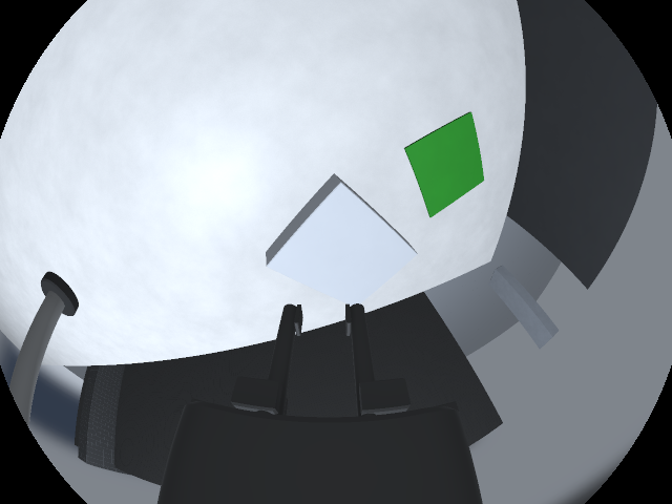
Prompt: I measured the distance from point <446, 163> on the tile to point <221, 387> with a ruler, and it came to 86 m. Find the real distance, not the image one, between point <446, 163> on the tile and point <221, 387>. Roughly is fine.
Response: I think there's been a mix-up: it looks like 86cm, not 86 m.

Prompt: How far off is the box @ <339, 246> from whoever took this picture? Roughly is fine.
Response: The box @ <339, 246> sits about 22cm away.

